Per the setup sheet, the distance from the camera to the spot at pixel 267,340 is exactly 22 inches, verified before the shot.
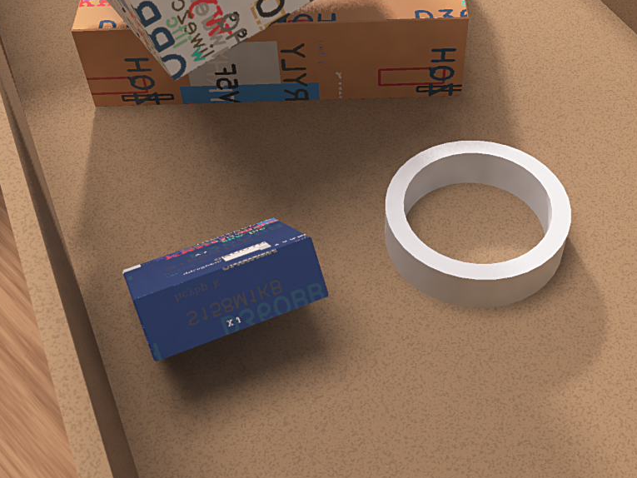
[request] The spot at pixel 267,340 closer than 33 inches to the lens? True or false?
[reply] True.
